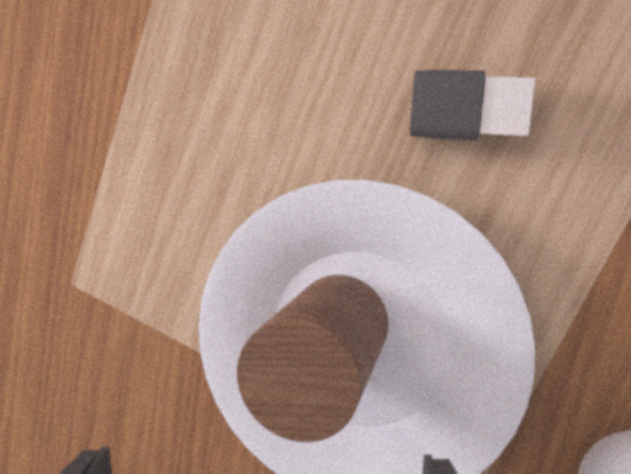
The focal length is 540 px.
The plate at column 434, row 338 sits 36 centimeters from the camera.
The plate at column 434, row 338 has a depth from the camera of 36 centimeters.
